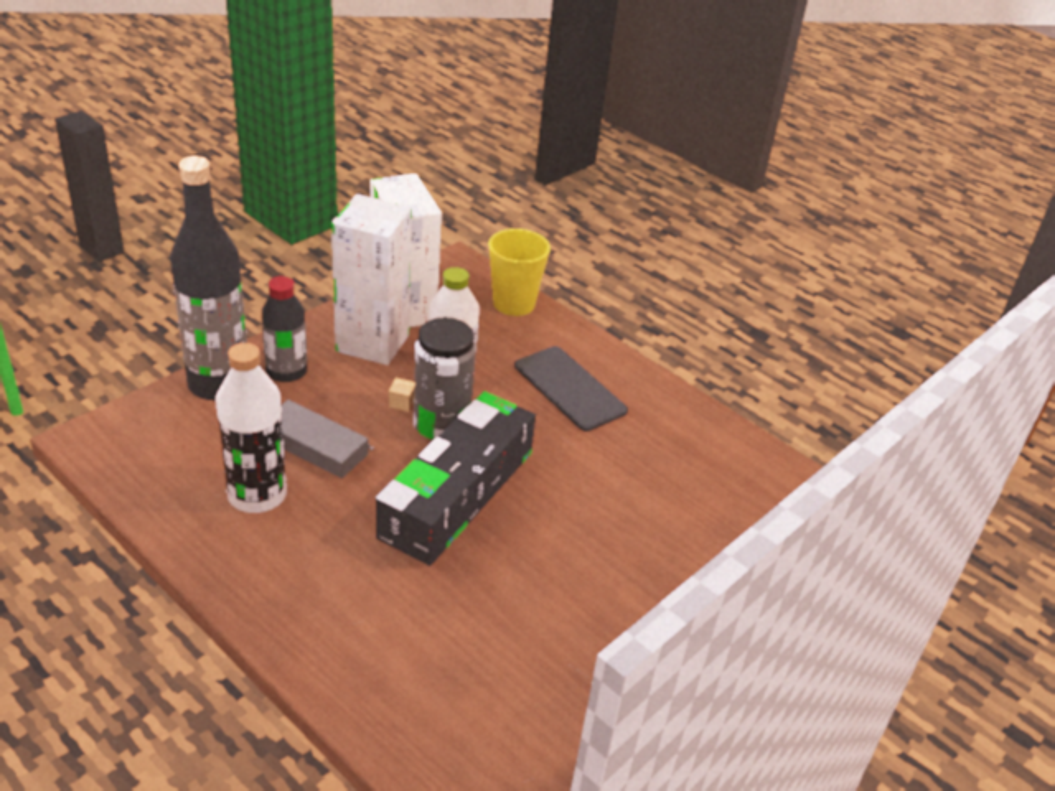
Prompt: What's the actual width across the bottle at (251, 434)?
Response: 2.4 inches

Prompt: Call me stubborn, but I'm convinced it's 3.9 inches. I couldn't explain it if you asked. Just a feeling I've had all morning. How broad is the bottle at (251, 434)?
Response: 2.4 inches

